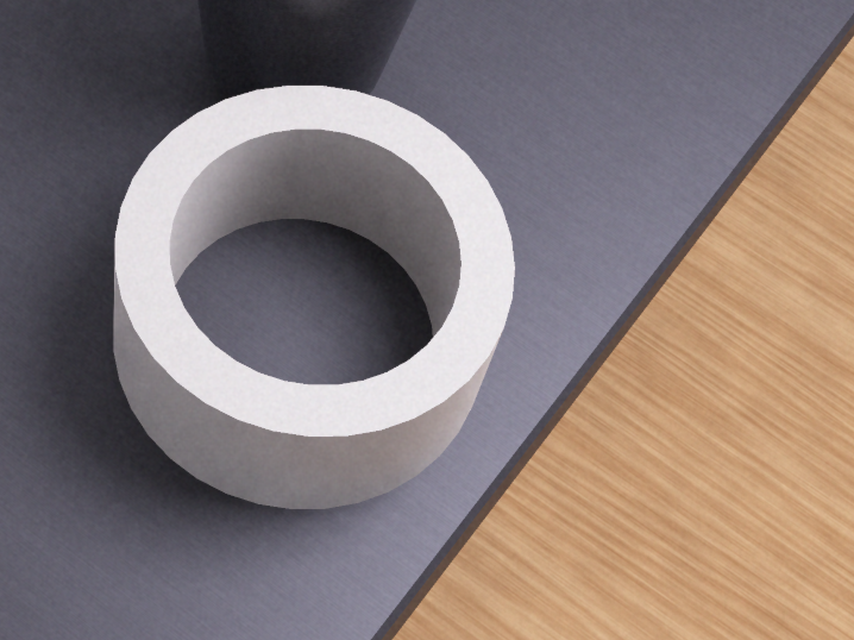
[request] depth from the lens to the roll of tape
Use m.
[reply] 0.554 metres
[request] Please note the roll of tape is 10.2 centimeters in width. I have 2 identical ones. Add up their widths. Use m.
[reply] 0.204 metres
